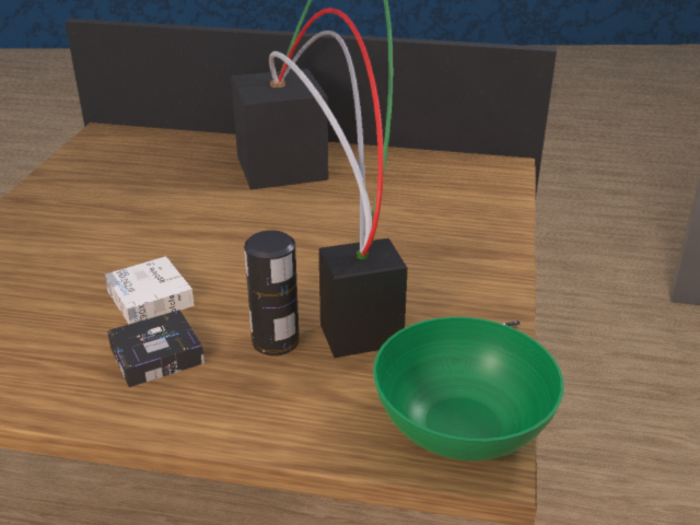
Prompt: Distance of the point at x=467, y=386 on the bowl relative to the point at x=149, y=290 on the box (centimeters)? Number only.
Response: 38.6

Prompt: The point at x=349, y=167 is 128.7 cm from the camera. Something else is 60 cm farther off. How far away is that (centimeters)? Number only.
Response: 188.7

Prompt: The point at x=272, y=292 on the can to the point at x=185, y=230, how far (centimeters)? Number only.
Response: 32.6

